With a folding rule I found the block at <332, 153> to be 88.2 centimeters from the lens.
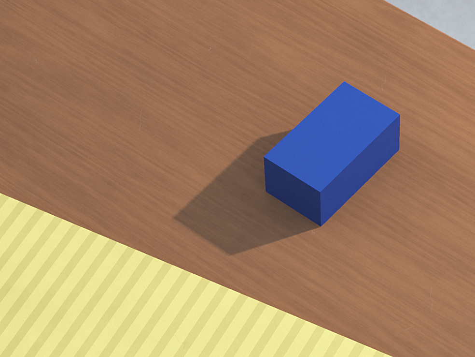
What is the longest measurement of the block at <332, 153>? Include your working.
Distance from the camera ≈ 88.2 cm (from the question)
Edges: (282, 201), (381, 103)
Size in pixels = √((381 - 282)² + (201 - 103)²) = 139 px
Focal length ≈ 2060 px
Actual size = distance from the camera × size in pixels / focal length = 88.2 × 139 / 2060 = 6.0 cm
